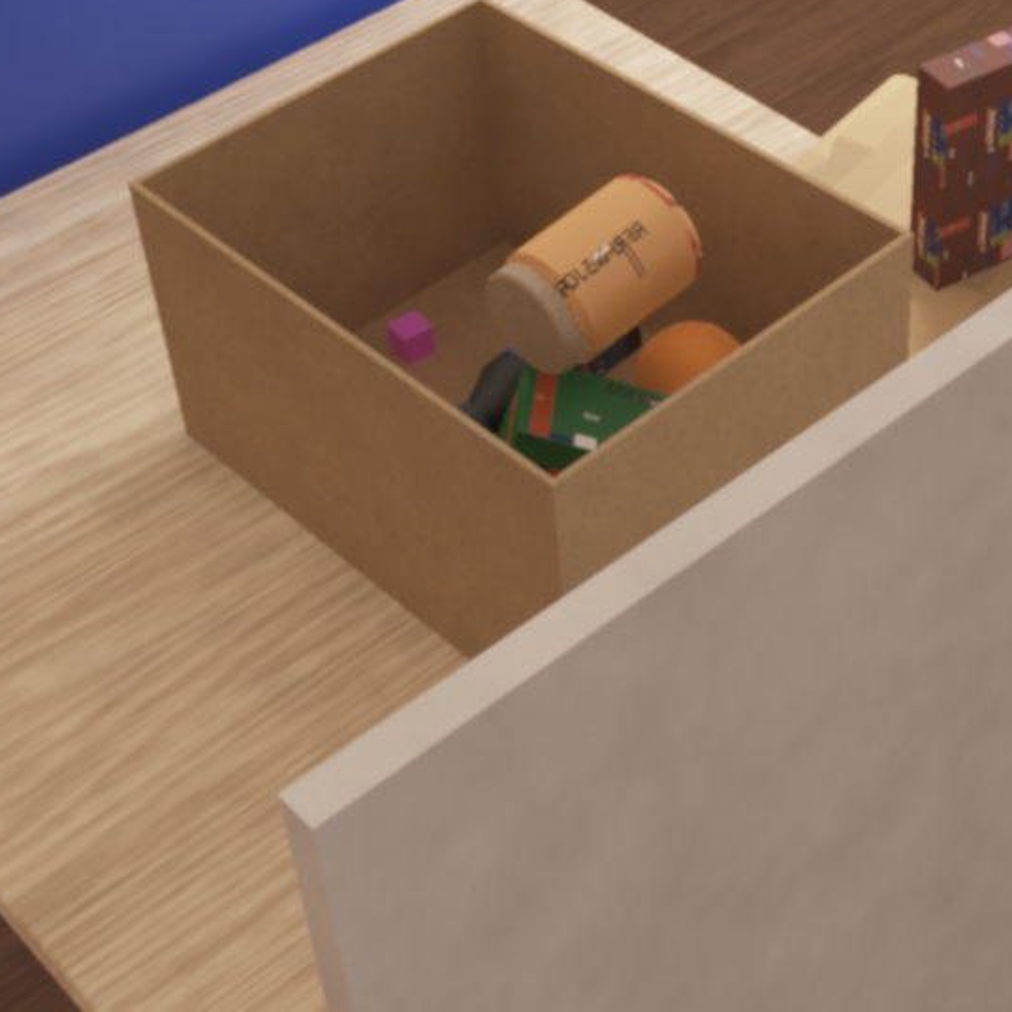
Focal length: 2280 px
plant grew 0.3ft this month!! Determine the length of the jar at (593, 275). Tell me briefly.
Around 0.4ft, longest side.
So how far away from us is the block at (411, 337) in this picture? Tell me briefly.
About 5.3ft.
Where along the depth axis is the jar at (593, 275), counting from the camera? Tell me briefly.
Estimated at 4.5ft.
